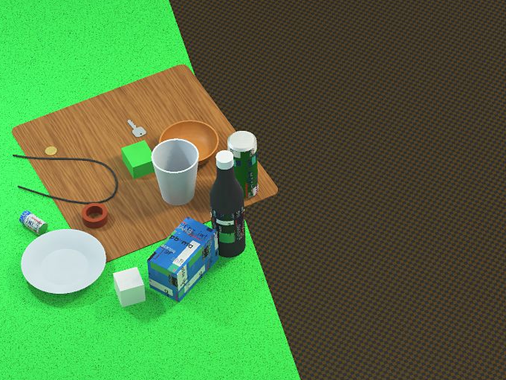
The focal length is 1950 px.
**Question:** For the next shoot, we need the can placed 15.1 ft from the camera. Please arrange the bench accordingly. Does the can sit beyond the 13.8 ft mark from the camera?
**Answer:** No

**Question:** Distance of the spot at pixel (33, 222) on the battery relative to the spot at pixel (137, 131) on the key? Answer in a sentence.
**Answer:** My estimate is 1 ft.

